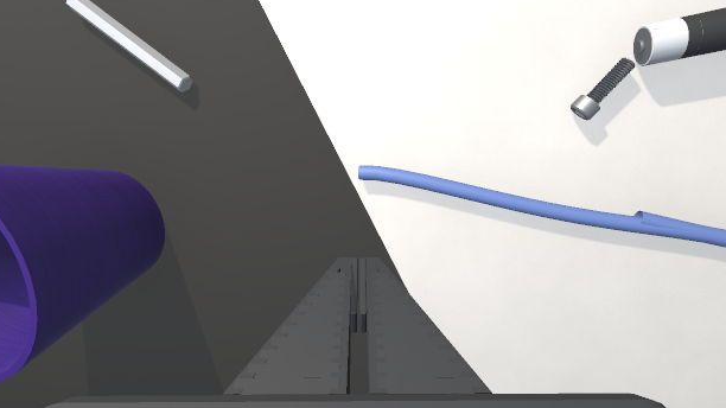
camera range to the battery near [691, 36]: 126 millimeters
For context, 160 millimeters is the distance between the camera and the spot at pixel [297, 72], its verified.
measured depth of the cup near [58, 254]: 129 millimeters
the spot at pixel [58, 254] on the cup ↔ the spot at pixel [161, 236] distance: 61 millimeters
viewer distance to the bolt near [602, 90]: 132 millimeters
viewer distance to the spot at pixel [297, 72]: 160 millimeters
